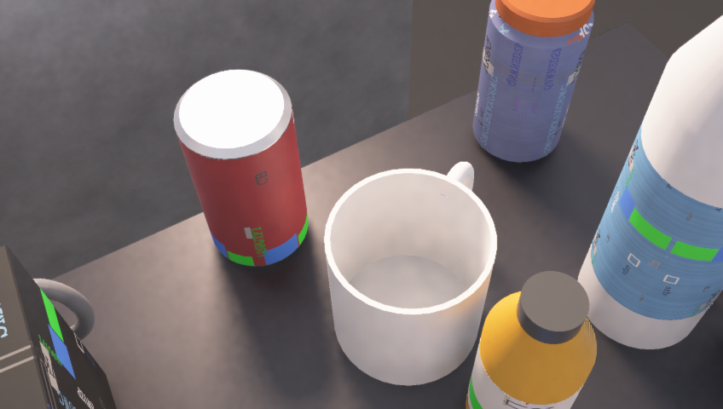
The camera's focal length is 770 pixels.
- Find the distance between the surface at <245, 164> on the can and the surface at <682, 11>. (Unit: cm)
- around 166 cm
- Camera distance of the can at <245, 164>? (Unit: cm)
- around 42 cm
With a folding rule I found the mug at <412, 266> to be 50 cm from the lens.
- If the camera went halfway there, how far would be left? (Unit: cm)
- 25 cm
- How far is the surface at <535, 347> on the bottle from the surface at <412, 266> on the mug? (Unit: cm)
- around 16 cm
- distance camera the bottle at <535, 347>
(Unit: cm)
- around 35 cm
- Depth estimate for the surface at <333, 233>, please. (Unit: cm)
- around 42 cm
